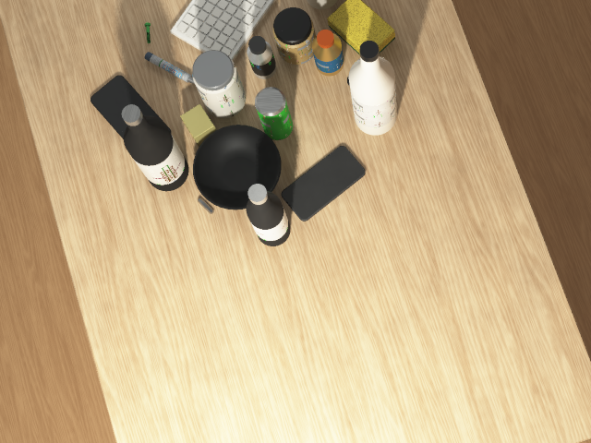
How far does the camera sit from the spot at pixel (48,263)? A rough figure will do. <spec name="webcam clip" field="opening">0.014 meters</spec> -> about 2.9 meters
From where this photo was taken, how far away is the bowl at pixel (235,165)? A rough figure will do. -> about 2.3 meters
